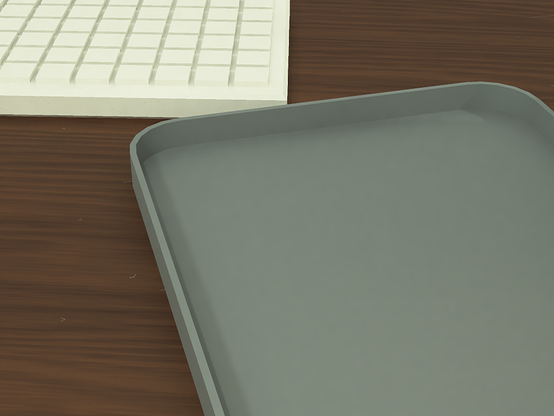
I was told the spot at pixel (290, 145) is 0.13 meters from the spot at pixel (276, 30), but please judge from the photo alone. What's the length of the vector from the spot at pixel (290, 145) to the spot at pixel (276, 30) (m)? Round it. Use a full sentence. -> The vector from the spot at pixel (290, 145) to the spot at pixel (276, 30) has a length of 0.11 meters.
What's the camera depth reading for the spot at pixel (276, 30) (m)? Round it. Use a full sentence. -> The distance from the camera to the spot at pixel (276, 30) is 0.53 meters.
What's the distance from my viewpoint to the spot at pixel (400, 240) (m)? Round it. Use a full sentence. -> The spot at pixel (400, 240) is at a depth of 0.38 meters.
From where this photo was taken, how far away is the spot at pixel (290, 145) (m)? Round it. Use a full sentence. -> Relative to the camera, the spot at pixel (290, 145) sits at a depth of 0.44 meters.
